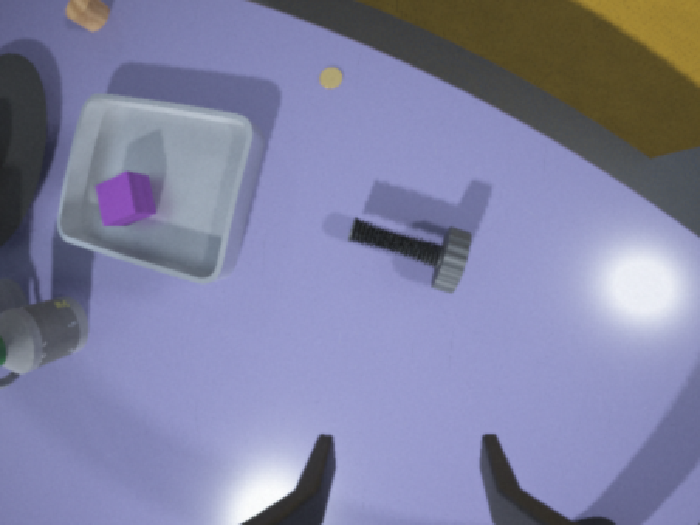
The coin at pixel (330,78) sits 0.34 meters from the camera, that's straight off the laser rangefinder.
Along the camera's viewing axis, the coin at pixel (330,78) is 0.34 meters out.
